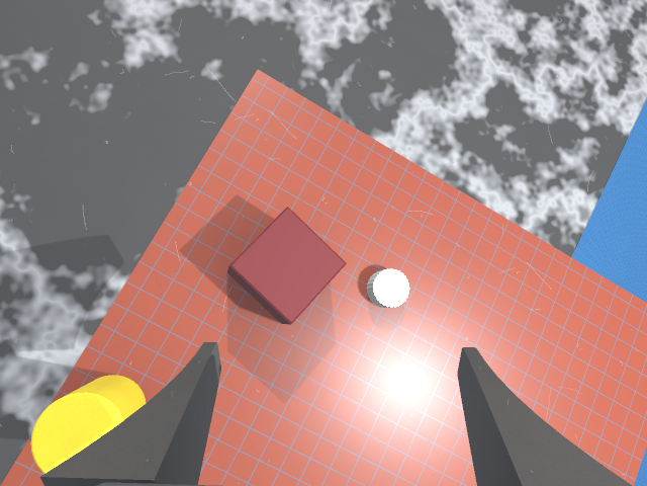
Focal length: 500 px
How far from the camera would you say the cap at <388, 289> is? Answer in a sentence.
The scene depth at the cap at <388, 289> is 13 inches.
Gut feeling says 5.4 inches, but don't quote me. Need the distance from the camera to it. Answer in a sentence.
The camera sees the cap at <388, 289> at a depth of 13 inches.
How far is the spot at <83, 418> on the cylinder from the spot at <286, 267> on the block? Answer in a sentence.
A straight line from the spot at <83, 418> on the cylinder to the spot at <286, 267> on the block would be 4.9 inches long.
